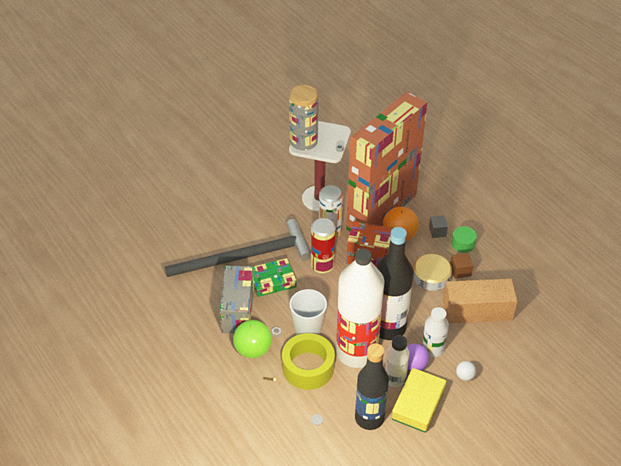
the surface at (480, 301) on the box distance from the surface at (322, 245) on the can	0.36 m.
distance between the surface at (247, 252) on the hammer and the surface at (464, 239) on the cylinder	0.5 m.
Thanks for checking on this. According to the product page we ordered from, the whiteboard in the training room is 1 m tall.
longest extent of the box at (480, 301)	0.15 m.
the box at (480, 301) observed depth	2.08 m.
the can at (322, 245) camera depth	2.15 m.
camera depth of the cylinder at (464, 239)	2.25 m.
